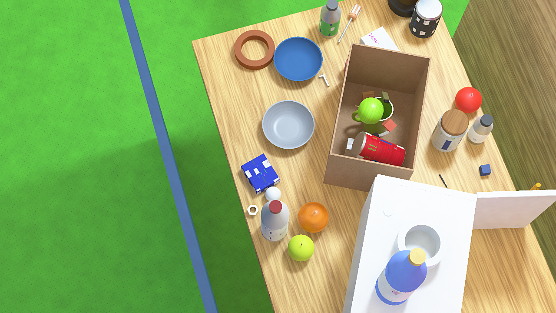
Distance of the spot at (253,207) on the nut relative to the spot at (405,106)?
0.5 meters.
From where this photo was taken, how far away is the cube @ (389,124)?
2.07 meters.
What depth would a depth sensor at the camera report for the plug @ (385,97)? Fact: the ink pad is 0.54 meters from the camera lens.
2.1 meters.
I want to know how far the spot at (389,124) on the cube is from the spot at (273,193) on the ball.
0.34 meters.
